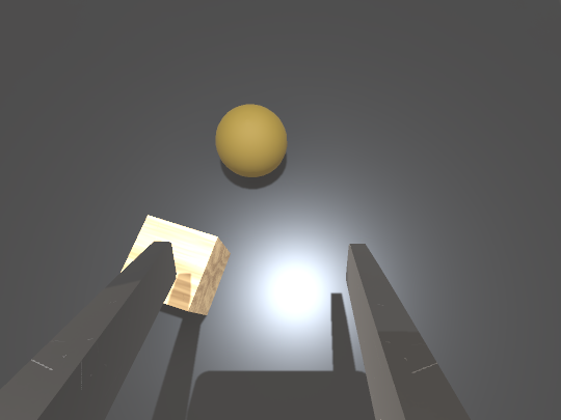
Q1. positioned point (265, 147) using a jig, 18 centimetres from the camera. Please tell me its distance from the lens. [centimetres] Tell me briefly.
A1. 18 centimetres, as you mentioned.

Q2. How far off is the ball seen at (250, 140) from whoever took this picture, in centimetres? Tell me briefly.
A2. It's 17.7 centimetres away.

